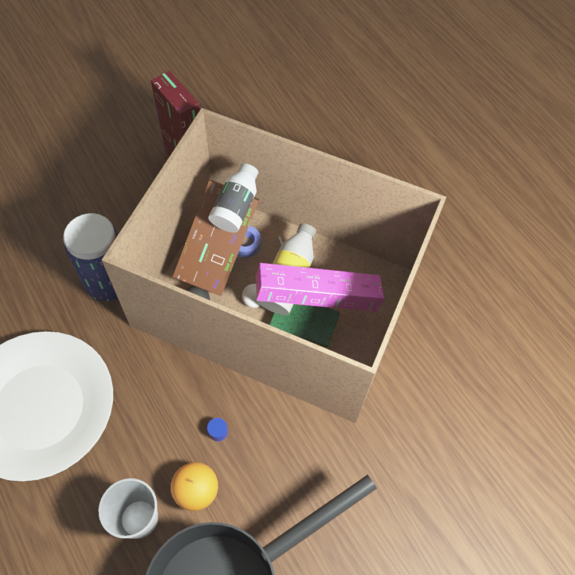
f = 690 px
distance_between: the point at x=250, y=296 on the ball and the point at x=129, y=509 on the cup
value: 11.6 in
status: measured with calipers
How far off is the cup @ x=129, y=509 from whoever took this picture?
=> ~31.1 in.
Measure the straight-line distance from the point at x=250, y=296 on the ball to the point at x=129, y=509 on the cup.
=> 11.6 in.
